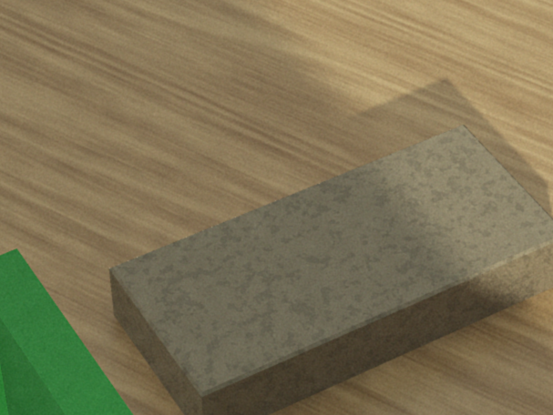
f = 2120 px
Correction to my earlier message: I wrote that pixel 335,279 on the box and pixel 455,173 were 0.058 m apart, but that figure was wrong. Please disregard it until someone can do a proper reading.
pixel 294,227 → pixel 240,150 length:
0.059 m
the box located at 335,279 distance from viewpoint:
0.566 m
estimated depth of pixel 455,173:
0.595 m
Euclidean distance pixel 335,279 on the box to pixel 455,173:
0.053 m
